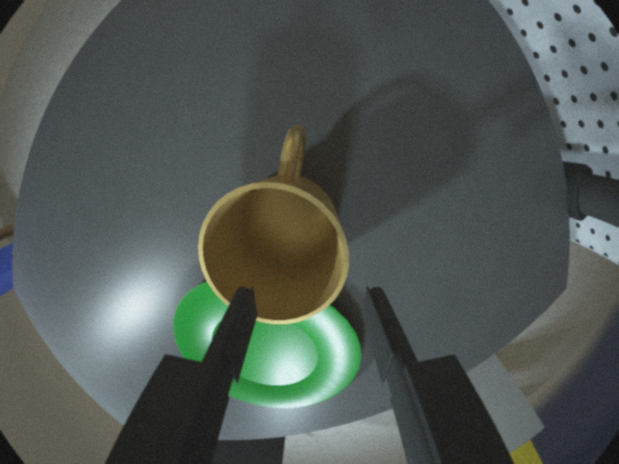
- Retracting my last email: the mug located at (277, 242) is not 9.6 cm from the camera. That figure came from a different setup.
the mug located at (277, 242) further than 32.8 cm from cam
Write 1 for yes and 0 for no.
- 0
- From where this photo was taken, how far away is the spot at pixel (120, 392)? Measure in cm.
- around 36.2 cm
